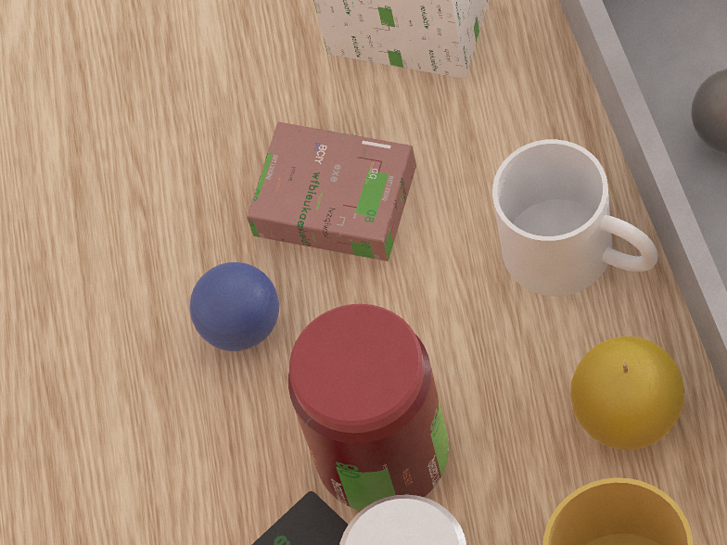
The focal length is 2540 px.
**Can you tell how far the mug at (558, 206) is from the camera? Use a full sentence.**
The scene depth at the mug at (558, 206) is 1.65 metres.

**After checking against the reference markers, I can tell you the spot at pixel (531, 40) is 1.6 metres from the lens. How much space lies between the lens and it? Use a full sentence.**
The camera is separated from the spot at pixel (531, 40) by 1.6 metres.

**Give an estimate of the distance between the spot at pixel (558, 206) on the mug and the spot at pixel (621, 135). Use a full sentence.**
Between the spot at pixel (558, 206) on the mug and the spot at pixel (621, 135), the distance is 0.06 metres.

